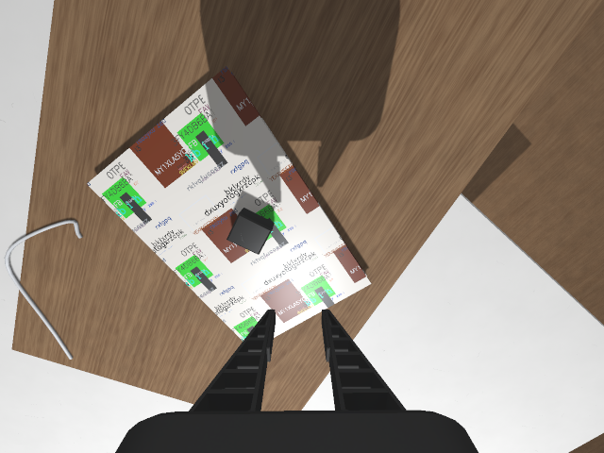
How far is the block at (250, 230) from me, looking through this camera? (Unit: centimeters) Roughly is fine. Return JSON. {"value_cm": 20}
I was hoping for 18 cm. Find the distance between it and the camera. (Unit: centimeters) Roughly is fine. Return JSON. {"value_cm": 20}
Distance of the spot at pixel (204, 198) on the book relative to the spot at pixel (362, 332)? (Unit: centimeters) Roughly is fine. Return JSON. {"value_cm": 25}
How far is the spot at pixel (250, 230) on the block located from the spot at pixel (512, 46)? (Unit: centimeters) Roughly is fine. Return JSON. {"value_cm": 27}
